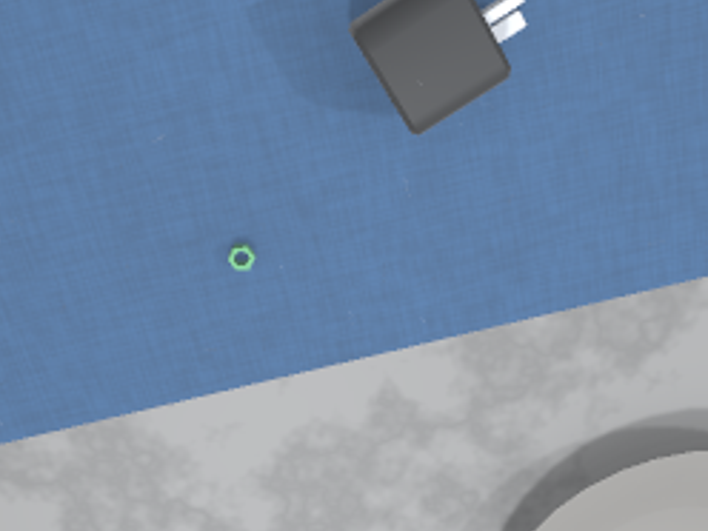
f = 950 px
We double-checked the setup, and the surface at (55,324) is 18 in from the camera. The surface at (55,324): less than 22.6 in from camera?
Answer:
yep
